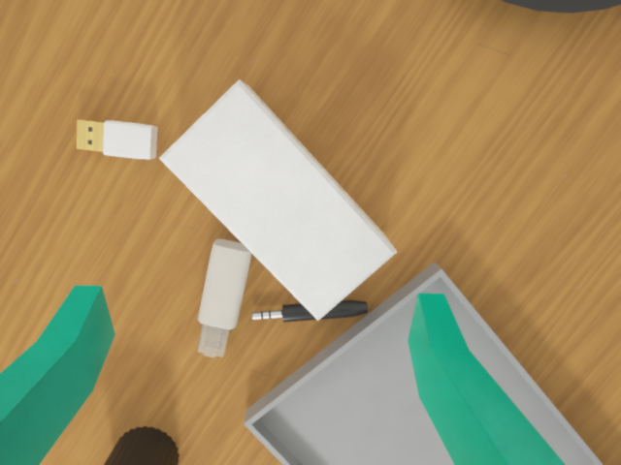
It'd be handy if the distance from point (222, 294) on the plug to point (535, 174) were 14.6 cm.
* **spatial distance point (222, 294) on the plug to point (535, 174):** 14.5 cm
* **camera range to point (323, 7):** 21 cm
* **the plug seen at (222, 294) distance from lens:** 22 cm
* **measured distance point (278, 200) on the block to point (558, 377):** 16.1 cm
